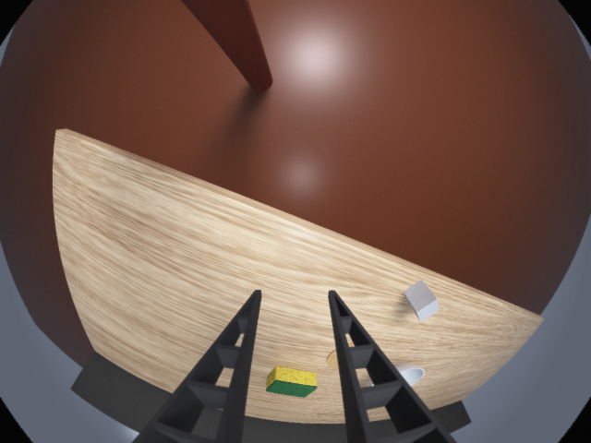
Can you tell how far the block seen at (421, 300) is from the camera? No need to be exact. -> ~25cm
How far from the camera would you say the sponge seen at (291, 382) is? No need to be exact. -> ~32cm
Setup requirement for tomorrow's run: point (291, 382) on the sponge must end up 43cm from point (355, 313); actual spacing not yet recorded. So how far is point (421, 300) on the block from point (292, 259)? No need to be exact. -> ~19cm
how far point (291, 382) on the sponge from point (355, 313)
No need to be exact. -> ~19cm
